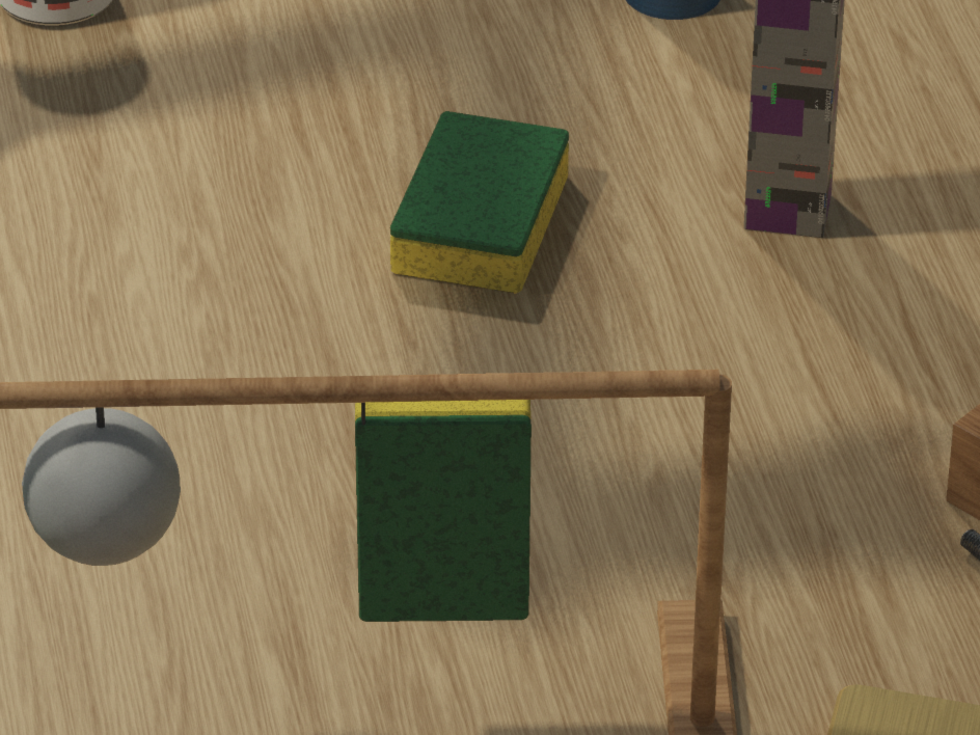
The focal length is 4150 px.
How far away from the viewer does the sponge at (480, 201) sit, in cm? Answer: I'd estimate 214 cm.
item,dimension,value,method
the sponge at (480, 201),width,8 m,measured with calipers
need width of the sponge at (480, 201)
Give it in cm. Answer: About 8 cm, going by the photo. Is 8 m a typo?
